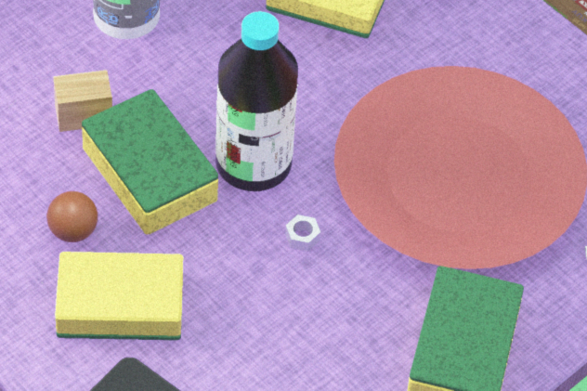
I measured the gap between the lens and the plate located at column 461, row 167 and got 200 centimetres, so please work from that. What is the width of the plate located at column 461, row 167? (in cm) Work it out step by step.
Depth = 200.0 cm (given)
Opposite edges: (337, 139), (585, 194)
Size in pixels = sqrt((585 - 337)^2 + (194 - 139)^2) = 254 px
Focal length ≈ 2320 px
Real size = depth * size in pixels / focal length = 200.0 * 254 / 2320 = 21.9 cm
